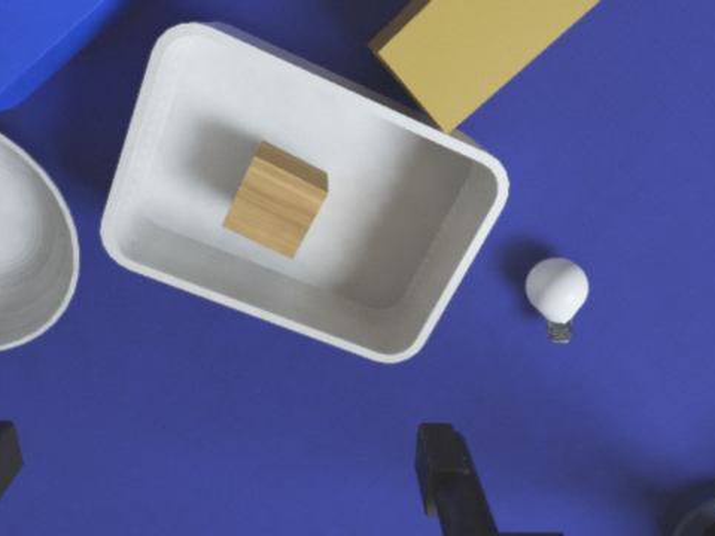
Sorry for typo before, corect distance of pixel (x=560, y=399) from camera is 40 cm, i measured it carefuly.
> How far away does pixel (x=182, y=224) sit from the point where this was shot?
around 33.2 cm
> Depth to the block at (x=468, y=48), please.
around 24.5 cm
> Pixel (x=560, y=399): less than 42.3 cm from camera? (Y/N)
Y
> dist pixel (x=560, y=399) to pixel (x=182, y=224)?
around 27.4 cm
